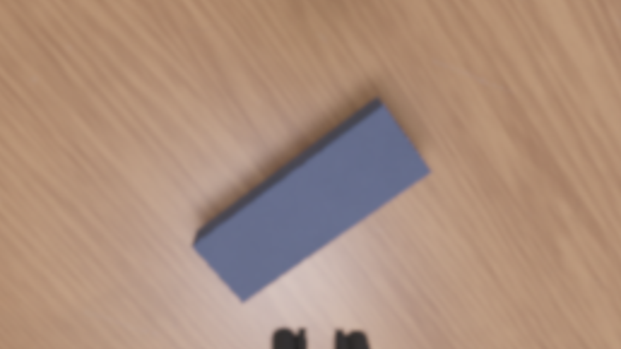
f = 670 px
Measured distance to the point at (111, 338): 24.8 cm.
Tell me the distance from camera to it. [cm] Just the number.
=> 24.8
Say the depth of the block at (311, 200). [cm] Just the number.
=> 21.8
